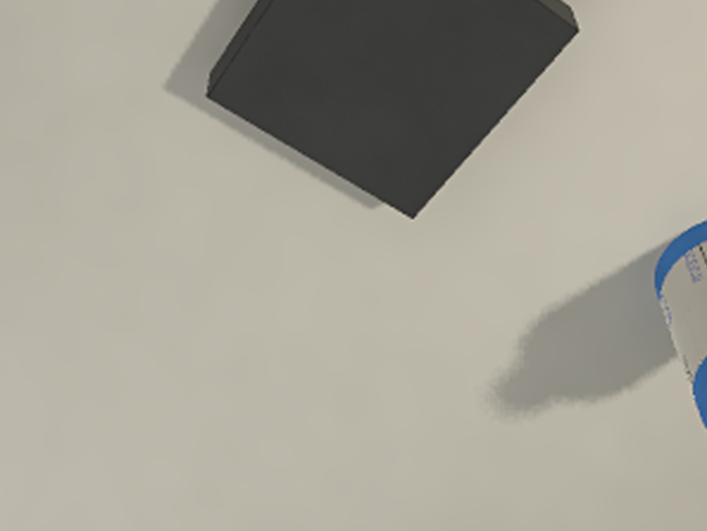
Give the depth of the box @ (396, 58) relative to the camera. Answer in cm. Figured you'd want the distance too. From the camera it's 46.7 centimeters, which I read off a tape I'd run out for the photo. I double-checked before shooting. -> 46.7 cm
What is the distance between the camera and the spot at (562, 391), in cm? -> 61.7 cm
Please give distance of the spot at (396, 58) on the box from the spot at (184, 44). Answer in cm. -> 9.4 cm
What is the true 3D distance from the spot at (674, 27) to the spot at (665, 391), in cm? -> 22.1 cm
